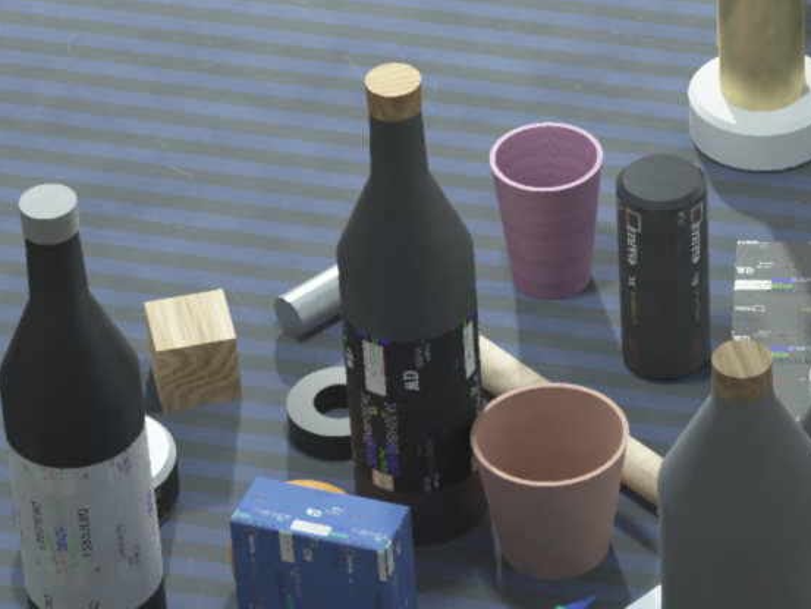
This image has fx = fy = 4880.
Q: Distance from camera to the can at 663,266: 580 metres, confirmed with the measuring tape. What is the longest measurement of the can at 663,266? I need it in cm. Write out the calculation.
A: 580 metres can't be right, so I'll go by the picture.
Depth ≈ 285.9 cm
Endpoints: (660, 154), (666, 379)
Size in the image = √((666 − 660)² + (379 − 154)²) = 225 px
Actual size = depth × size in the image / focal length = 285.9 × 225 / 4880 = 13.2 cm
